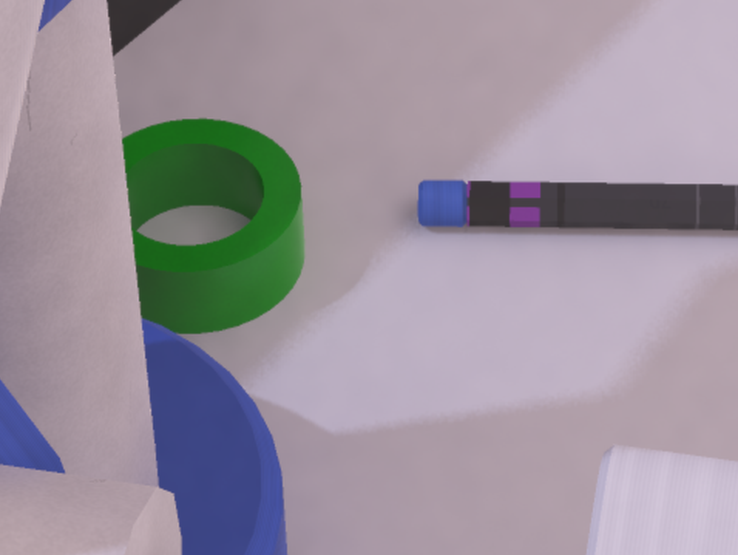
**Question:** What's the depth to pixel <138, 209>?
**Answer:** 74 cm.

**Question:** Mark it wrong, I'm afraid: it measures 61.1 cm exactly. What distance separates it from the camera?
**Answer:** 61.1 cm.

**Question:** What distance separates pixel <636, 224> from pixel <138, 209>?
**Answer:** 9.2 cm.

